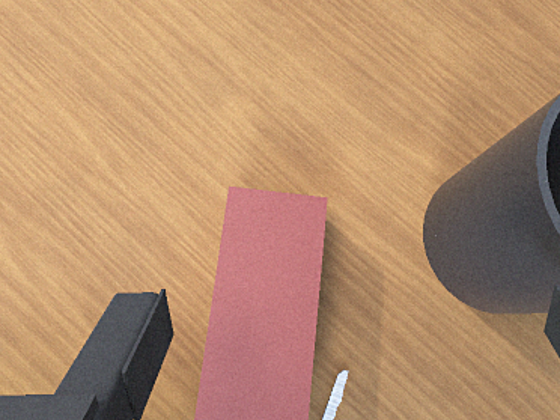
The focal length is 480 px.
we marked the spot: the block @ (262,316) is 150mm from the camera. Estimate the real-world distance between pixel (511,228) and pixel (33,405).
I get 107mm.
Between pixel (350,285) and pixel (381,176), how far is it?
Straight line: 45mm.
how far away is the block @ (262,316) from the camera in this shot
The stated value is 150mm.
